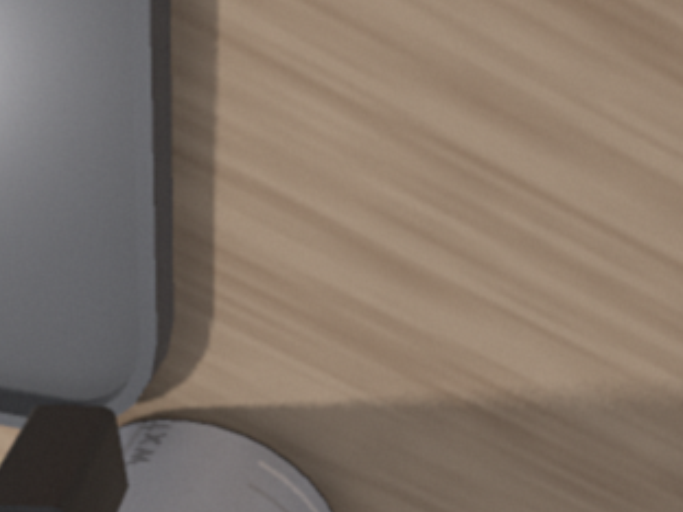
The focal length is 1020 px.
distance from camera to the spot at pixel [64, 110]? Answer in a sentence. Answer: The camera is separated from the spot at pixel [64, 110] by 21.1 cm.
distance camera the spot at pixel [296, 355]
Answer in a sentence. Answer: Relative to the camera, the spot at pixel [296, 355] sits at a depth of 22.8 cm.
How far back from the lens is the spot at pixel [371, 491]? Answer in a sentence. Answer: The spot at pixel [371, 491] is at a depth of 24 cm.
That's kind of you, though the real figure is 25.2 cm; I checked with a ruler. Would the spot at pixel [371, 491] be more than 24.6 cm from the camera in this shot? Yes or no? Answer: yes
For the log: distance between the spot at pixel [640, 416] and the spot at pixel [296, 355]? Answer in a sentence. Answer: Measured in 3D, the distance from the spot at pixel [640, 416] to the spot at pixel [296, 355] is 8.1 cm.
